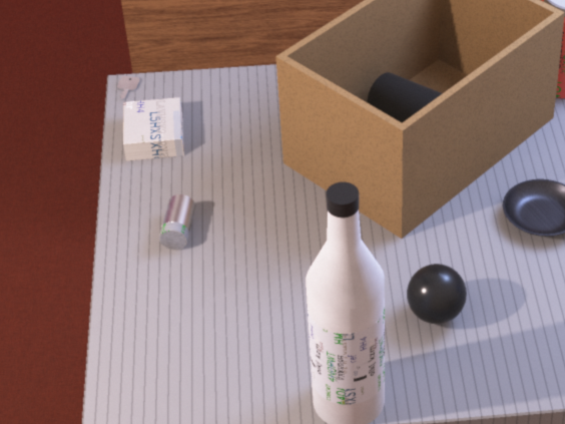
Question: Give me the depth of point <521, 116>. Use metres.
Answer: 1.69 m.

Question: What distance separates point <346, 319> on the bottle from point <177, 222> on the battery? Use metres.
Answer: 0.37 m.

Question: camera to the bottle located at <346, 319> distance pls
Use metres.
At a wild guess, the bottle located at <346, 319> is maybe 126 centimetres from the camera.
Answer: 1.31 m.

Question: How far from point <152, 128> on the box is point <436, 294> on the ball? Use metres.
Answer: 0.47 m.

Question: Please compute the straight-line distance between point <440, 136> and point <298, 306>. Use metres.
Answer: 0.25 m.

